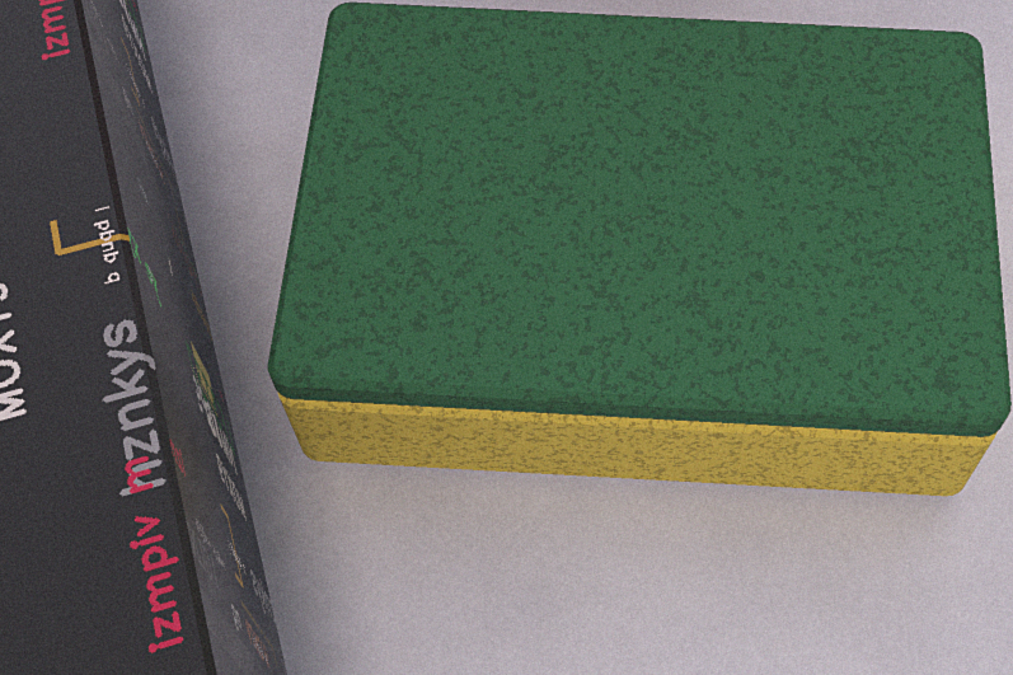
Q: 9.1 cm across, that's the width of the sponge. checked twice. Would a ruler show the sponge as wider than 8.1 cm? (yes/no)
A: Yes
